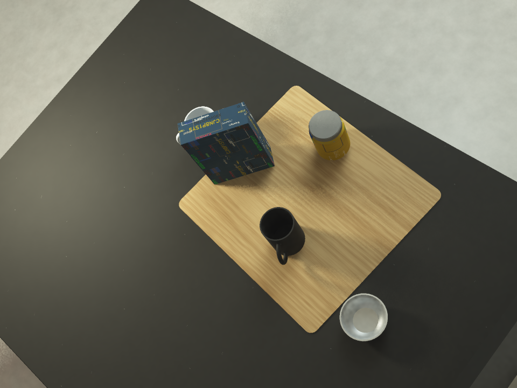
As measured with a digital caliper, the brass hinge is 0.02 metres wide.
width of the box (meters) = 0.17
